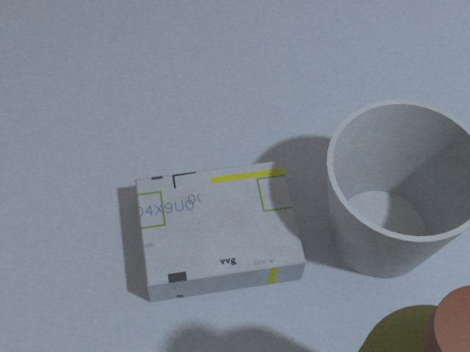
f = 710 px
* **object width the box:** 3.4 in
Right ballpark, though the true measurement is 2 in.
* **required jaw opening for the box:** 2 in
